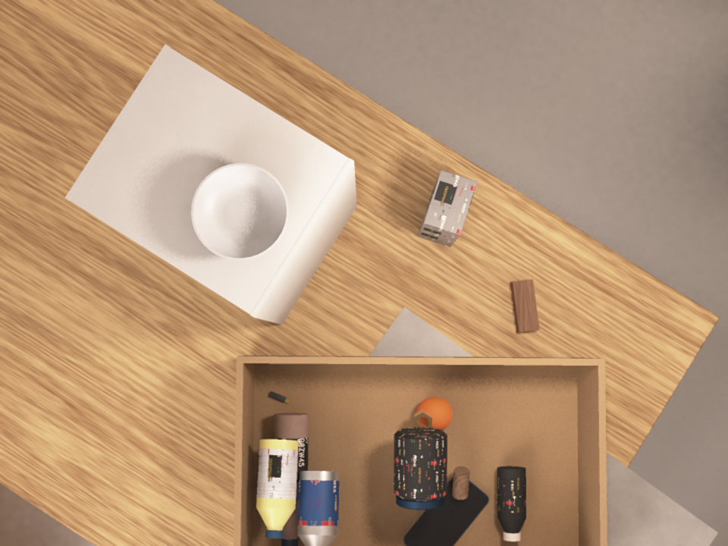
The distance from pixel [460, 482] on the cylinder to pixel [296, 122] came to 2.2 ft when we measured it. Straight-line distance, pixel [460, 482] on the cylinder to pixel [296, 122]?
2.2 ft
